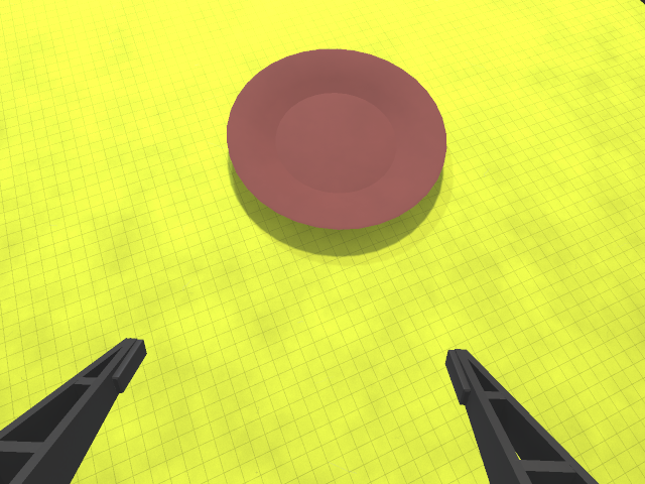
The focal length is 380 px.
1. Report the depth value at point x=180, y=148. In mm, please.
421
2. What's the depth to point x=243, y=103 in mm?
423
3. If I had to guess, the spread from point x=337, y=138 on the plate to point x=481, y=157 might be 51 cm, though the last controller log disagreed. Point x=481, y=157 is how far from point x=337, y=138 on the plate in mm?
166
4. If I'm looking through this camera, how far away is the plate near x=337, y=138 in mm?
430
